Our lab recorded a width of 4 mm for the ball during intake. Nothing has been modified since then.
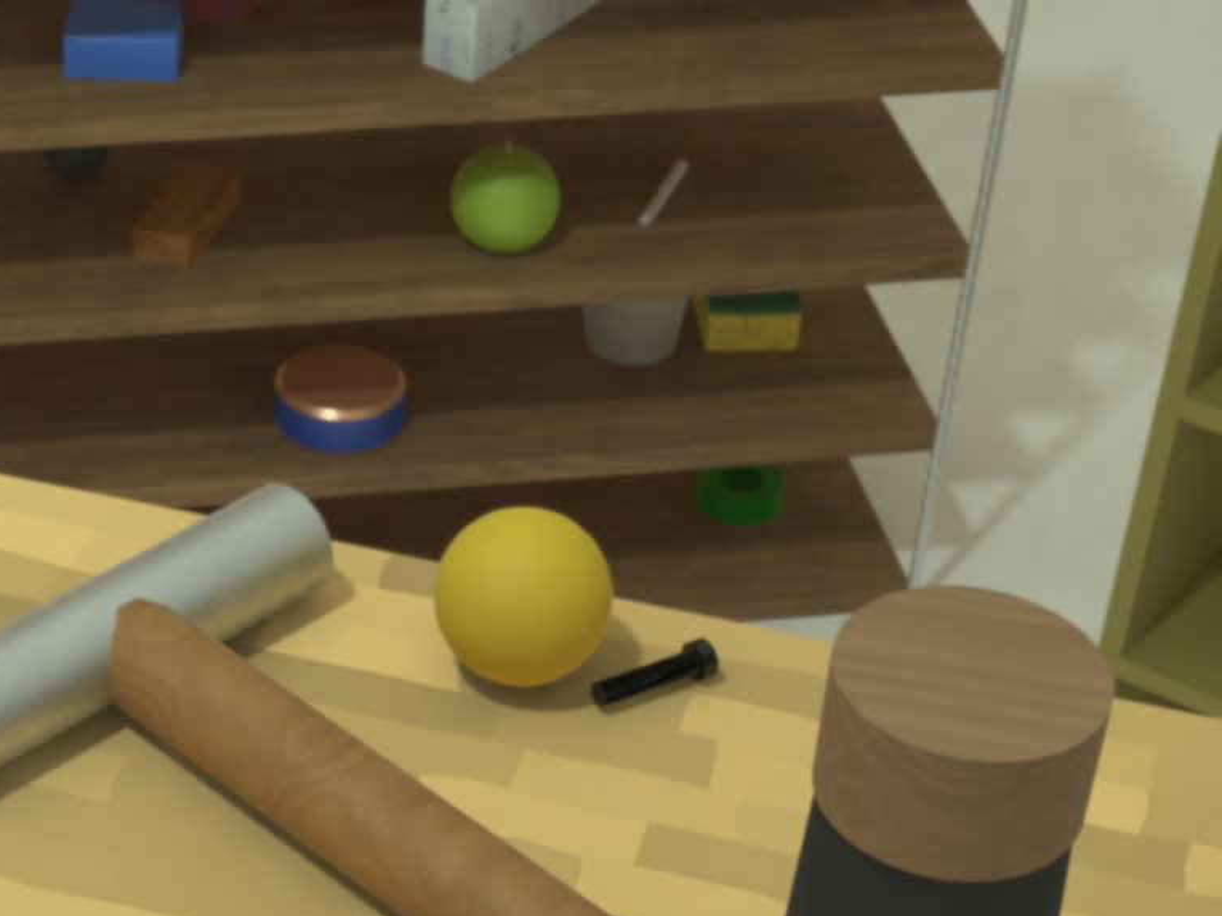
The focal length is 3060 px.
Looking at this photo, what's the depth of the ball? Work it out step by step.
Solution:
4 mm can't be right, so I'll go by the picture.
Actual span ~ 3.9 cm
Edges: (434, 596), (612, 596)
Span in pixels = 612 - 434 = 178 px
Depth = focal length * actual span / span in pixels = 3060 * 3.9 / 178 = 67.0 cm
